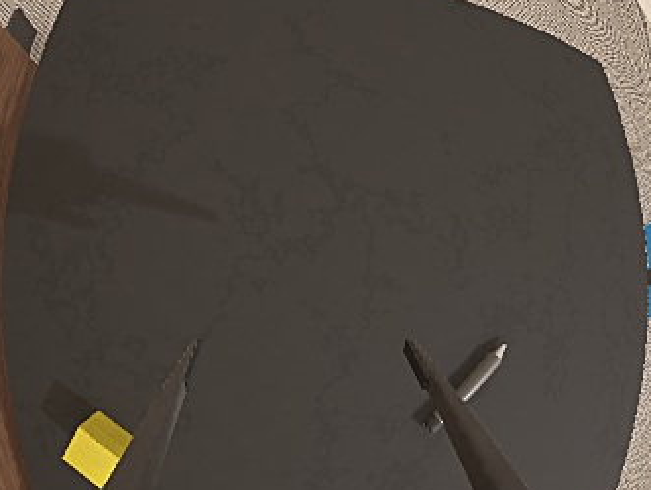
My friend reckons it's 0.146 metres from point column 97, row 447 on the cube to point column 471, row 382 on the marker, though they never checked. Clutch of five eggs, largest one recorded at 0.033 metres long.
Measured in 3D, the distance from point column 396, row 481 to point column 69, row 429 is 0.27 metres.
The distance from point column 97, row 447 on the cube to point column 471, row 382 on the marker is 0.279 metres.
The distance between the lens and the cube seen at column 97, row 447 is 0.159 metres.
